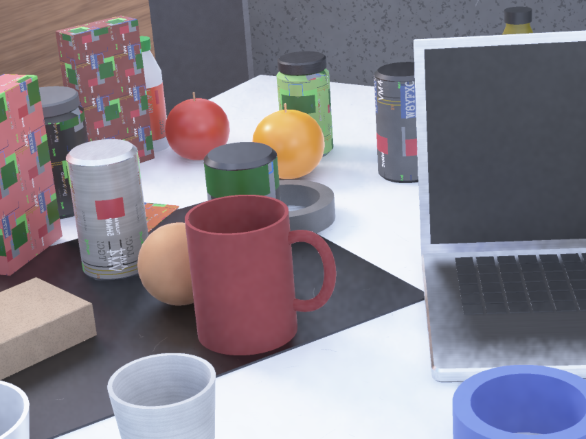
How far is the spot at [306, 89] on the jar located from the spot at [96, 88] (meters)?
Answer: 0.242 metres
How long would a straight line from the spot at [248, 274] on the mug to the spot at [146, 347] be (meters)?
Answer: 0.119 metres
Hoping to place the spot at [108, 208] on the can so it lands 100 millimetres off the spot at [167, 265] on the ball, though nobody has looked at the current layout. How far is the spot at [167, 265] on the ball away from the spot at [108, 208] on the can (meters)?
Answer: 0.103 metres
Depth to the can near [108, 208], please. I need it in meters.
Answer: 1.066 metres
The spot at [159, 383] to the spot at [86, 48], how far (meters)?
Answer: 0.645 metres
